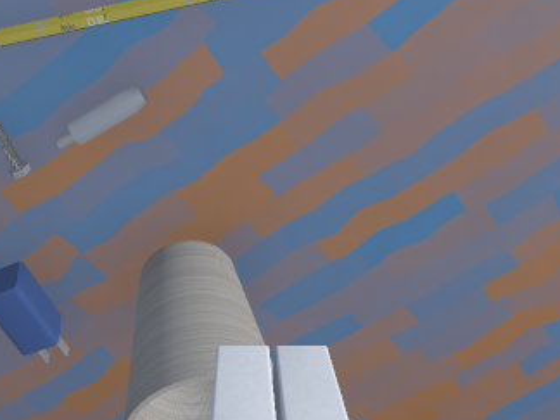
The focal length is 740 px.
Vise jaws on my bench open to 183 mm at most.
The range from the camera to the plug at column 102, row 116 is 346 mm.
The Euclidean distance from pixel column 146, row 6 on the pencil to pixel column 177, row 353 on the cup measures 157 mm.
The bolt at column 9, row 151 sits 351 mm from the camera.
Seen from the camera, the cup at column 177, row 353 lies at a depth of 333 mm.
